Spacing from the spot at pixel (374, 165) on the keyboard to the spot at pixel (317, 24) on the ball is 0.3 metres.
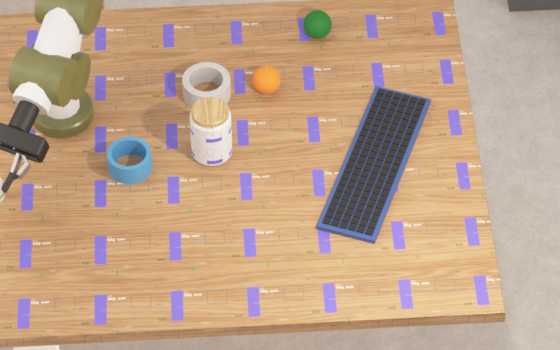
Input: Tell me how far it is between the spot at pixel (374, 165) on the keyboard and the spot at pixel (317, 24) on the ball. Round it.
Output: 0.3 metres
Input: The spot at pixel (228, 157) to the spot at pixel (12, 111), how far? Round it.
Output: ~0.4 metres
